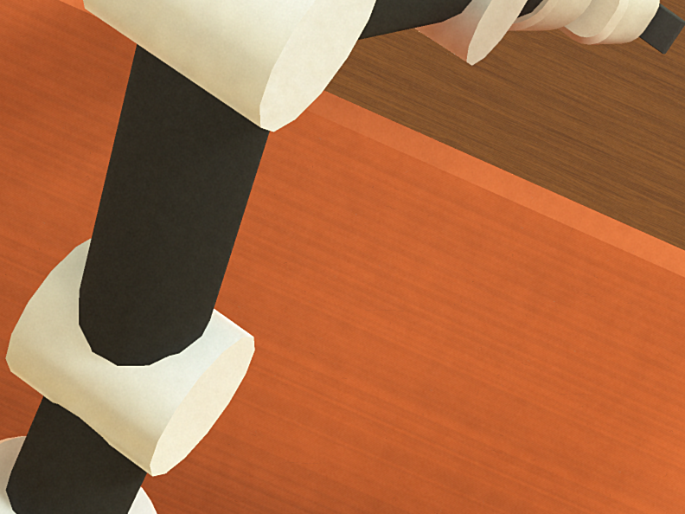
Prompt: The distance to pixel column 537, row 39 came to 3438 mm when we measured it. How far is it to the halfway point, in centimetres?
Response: 171.9

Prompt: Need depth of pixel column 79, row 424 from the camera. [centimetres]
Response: 65.7

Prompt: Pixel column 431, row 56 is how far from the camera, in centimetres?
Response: 321

